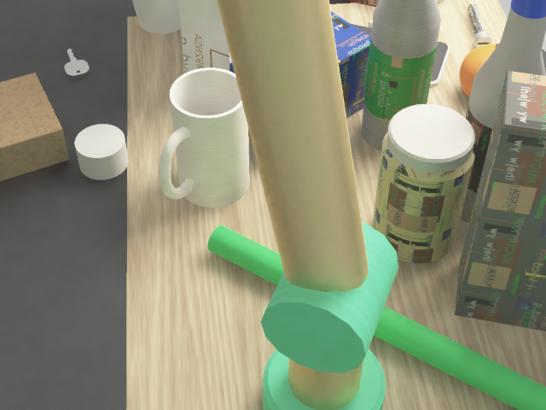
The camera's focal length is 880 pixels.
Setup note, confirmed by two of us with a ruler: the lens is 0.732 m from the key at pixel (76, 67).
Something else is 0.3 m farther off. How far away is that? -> It works out to 1.032 m.
